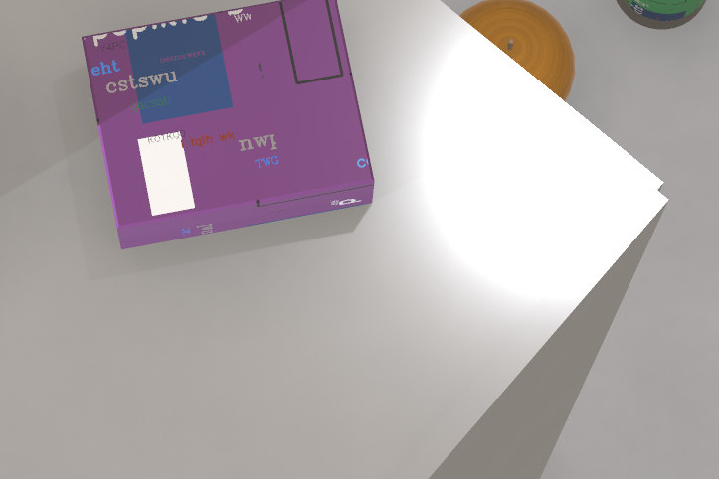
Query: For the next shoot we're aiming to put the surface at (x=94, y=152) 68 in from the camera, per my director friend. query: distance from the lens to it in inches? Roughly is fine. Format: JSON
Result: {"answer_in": 40}
